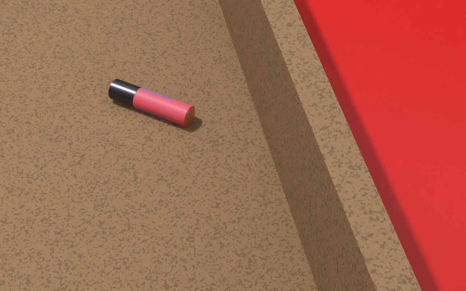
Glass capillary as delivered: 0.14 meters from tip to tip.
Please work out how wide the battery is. 0.01 meters.
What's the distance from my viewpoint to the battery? 0.424 meters.
